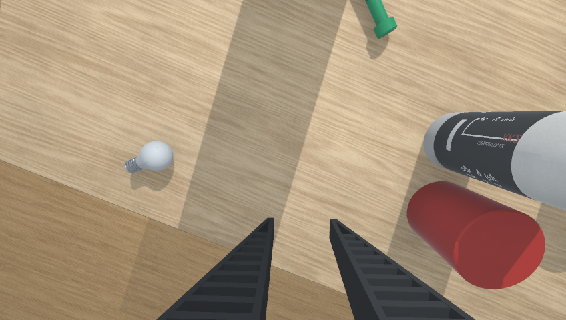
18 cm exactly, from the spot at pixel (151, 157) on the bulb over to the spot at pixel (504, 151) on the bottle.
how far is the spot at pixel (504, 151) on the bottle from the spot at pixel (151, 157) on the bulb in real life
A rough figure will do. 18 cm
